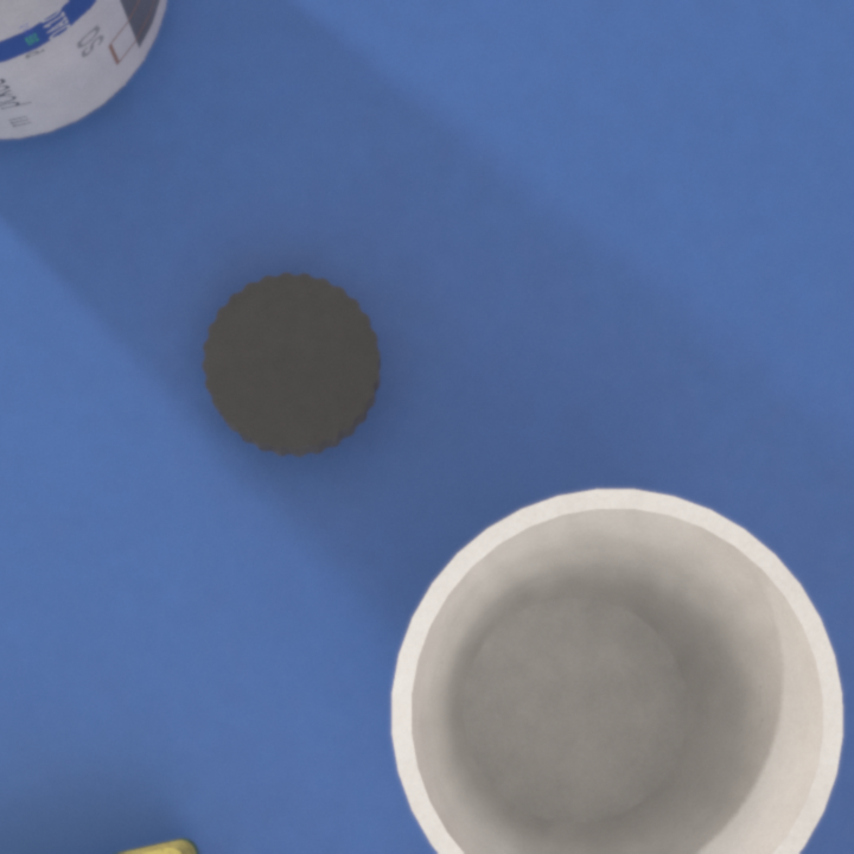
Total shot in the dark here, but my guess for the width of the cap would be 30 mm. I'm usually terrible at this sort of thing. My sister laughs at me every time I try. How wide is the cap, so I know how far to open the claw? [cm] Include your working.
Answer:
Depth ≈ 45.1 cm
Endpoints: (202, 364), (380, 364)
Span in the image = 380 - 202 = 178 px
Focal length ≈ 2400 px
Actual span = depth * span in the image / focal length = 45.1 * 178 / 2400 = 3.3 cm
